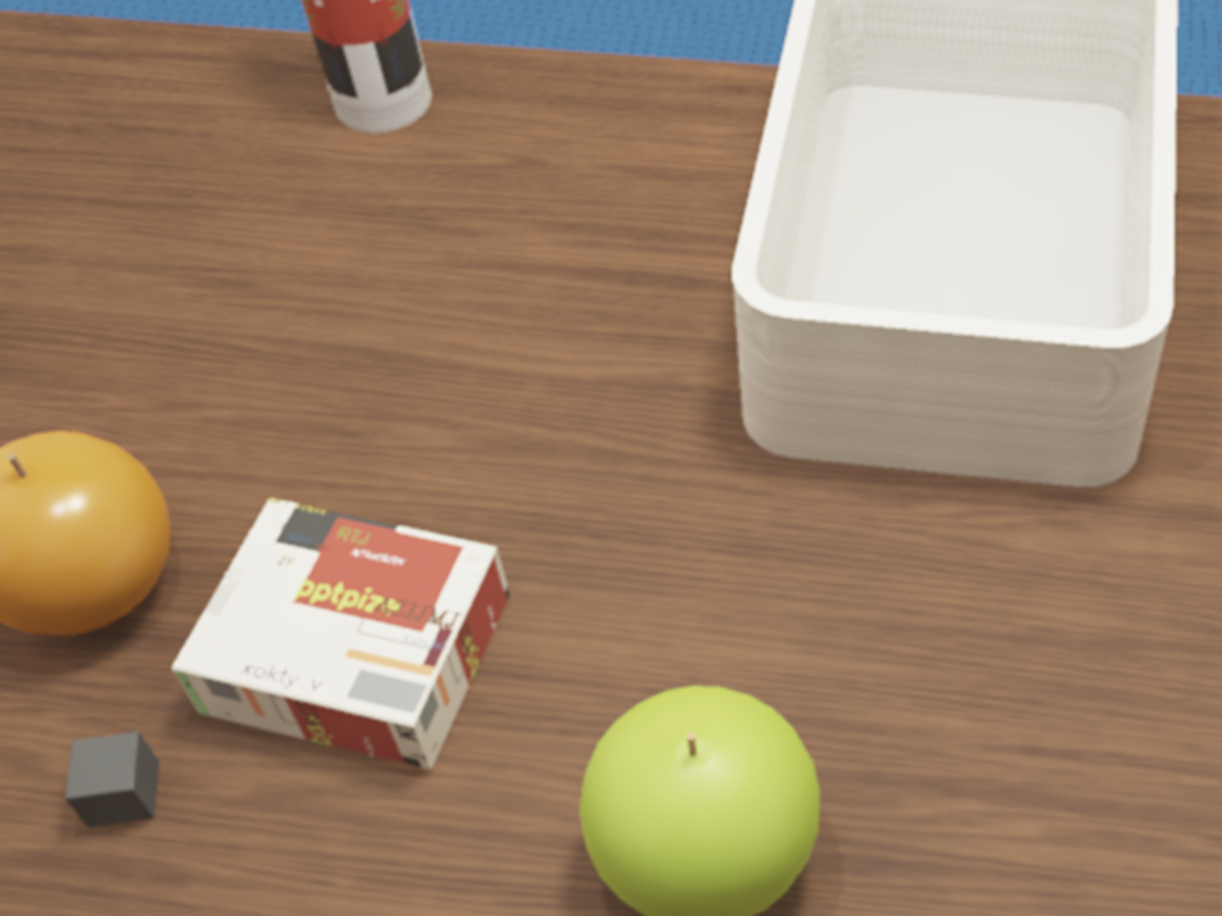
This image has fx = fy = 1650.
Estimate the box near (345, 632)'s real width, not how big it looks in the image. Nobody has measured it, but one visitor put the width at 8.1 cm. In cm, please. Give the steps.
Depth ≈ 54.9 cm
Endpoints: (214, 597), (478, 662)
Apparent size = sqrt((478 - 214)^2 + (662 - 597)^2) = 272 px
Real size = depth * apparent size / focal length = 54.9 * 272 / 1650 = 9.1 cm
